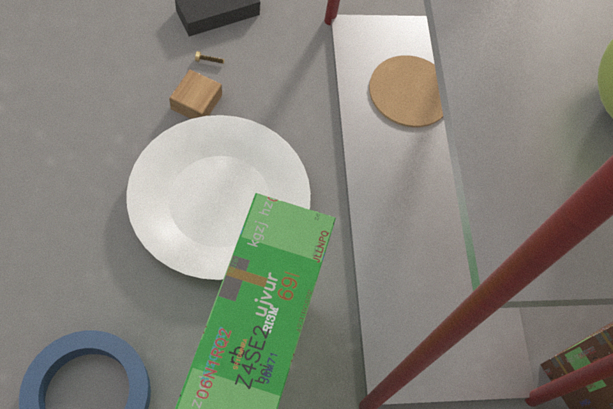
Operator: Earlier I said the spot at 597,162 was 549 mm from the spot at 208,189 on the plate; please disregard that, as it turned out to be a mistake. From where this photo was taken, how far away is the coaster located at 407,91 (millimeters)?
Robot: 767 millimeters.
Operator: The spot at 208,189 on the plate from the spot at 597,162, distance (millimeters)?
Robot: 418 millimeters.
